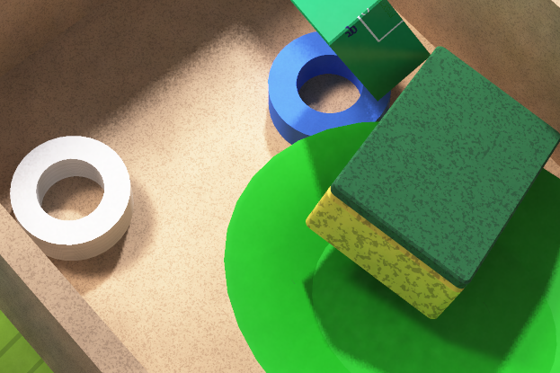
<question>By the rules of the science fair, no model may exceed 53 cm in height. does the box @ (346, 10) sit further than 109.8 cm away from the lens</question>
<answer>no</answer>
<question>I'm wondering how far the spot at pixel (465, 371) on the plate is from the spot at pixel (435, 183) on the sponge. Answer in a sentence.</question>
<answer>The distance from the spot at pixel (435, 183) on the sponge to the spot at pixel (465, 371) on the plate is 7.8 cm.</answer>
